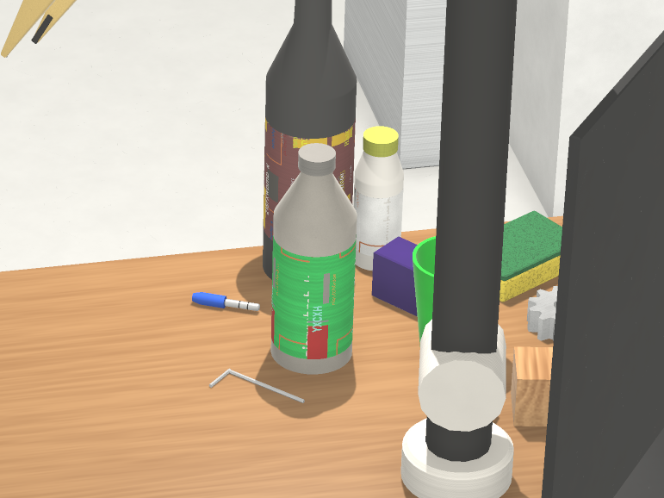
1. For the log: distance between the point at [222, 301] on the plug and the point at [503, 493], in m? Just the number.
0.34
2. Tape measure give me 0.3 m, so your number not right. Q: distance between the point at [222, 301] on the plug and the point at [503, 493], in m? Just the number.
0.3
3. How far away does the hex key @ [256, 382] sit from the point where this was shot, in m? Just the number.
2.28
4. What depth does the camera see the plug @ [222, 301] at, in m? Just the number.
2.36
